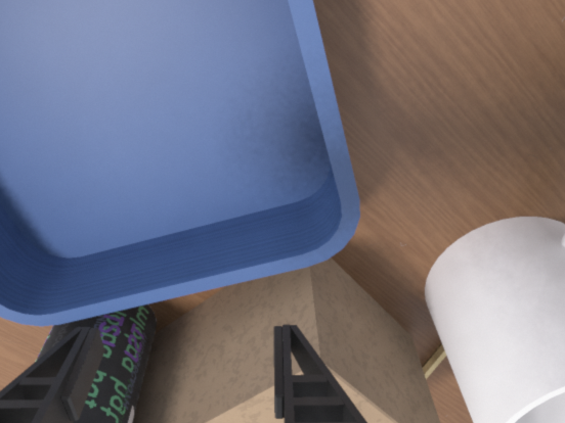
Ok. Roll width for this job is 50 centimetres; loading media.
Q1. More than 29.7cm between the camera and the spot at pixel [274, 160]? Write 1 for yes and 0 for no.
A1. 0

